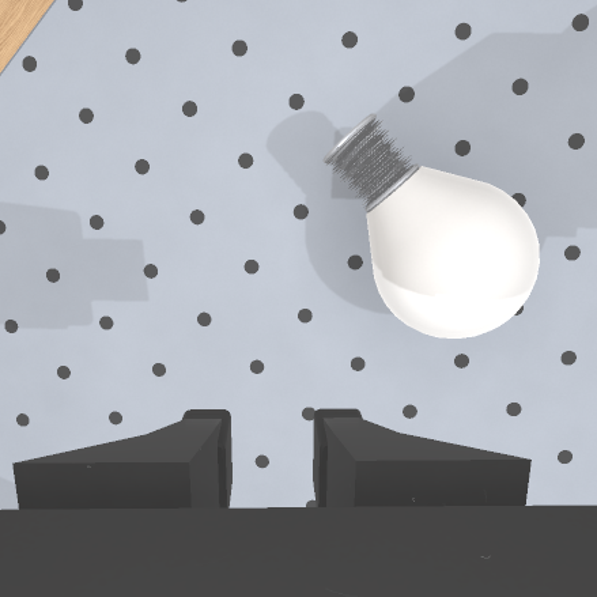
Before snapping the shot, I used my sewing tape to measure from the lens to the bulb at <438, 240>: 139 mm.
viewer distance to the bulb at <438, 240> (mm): 139
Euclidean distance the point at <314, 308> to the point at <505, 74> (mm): 91
